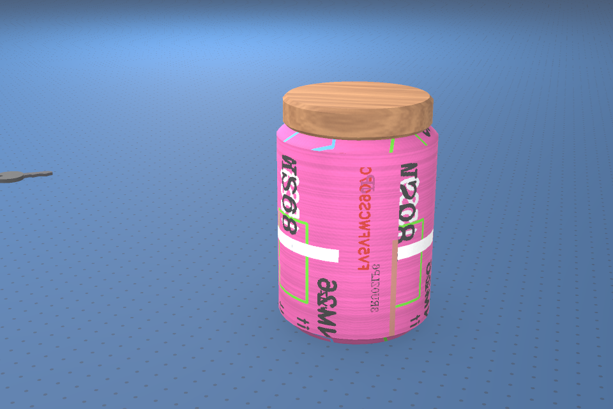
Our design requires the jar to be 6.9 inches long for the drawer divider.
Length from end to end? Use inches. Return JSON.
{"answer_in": 5.4}
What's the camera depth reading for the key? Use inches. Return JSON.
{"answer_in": 27}
